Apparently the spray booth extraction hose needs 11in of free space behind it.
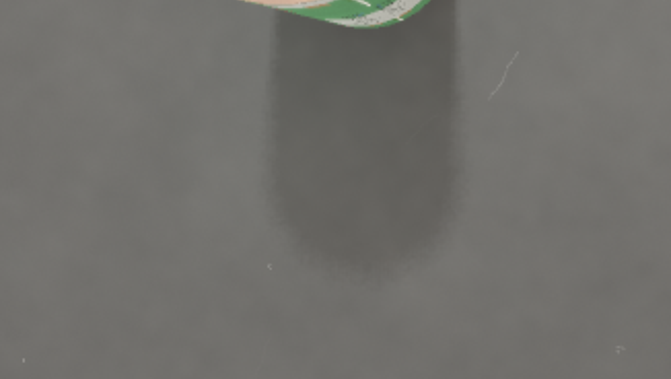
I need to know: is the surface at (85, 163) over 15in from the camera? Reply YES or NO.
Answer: NO
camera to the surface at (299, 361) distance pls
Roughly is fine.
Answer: 12in
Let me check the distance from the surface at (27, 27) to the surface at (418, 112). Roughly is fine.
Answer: 6in
